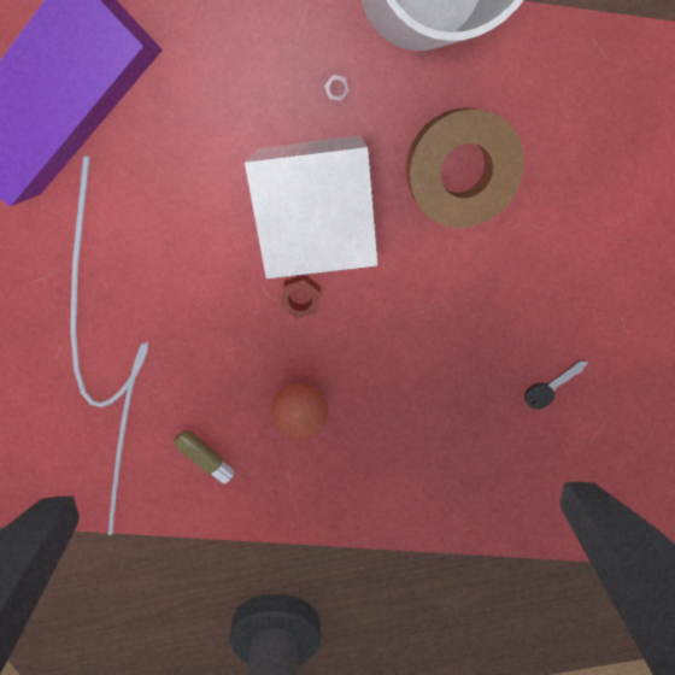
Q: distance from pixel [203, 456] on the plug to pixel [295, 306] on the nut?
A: 0.148 m.
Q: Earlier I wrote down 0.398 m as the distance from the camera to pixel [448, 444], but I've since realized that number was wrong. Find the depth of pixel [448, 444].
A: 0.429 m.
